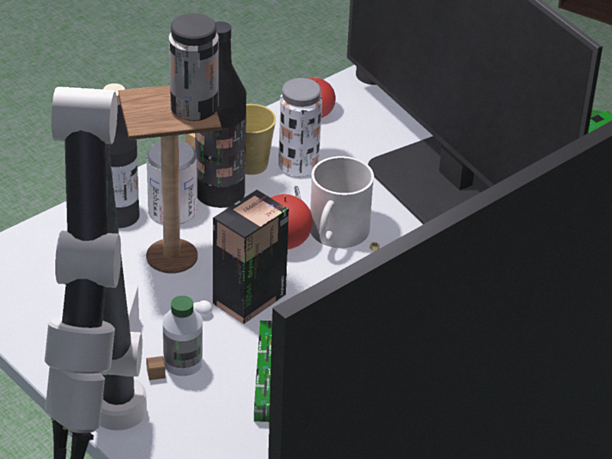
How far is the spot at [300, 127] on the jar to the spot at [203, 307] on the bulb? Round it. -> 0.4 metres
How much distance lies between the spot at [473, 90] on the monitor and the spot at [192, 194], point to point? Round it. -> 0.4 metres
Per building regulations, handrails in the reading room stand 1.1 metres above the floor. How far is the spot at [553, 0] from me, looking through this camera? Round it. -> 4.5 metres
